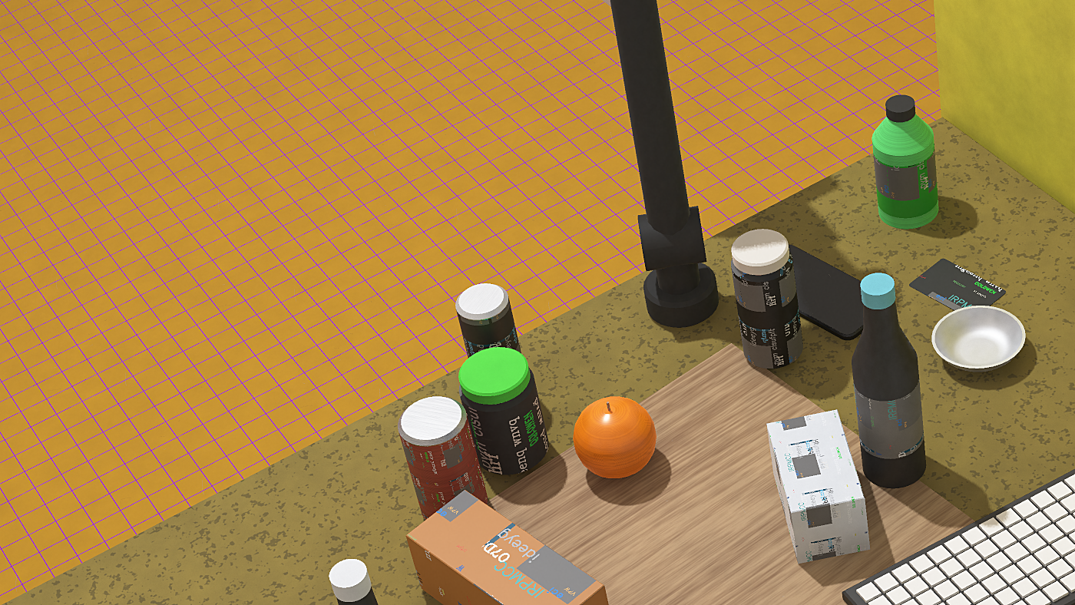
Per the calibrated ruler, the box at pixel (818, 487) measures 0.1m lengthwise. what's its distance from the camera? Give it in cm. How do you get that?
Real size ~ 10.0 cm (your figure)
Endpoints: (800, 417), (838, 555)
Size in the image = sqrt((838 - 800)**2 + (555 - 417)**2) = 143 px
Focal length ~ 2400 px
Distance = focal length * real size / size in the image = 2400 * 10.0 / 143 = 167.8 cm
